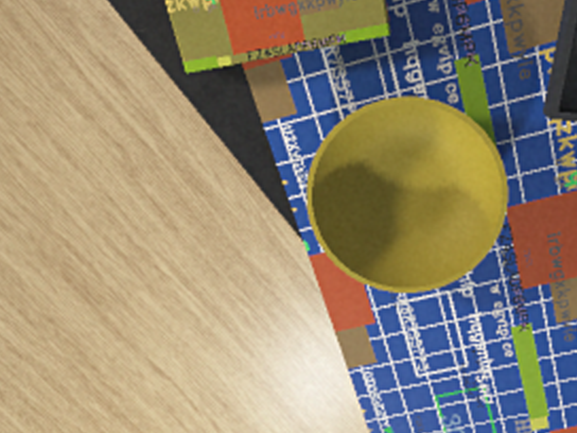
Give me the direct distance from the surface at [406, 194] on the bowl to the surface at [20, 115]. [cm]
Between the surface at [406, 194] on the bowl and the surface at [20, 115], the distance is 104.1 centimeters.
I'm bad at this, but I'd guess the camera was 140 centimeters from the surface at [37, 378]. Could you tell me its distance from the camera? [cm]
The camera sees the surface at [37, 378] at a depth of 145.1 centimeters.
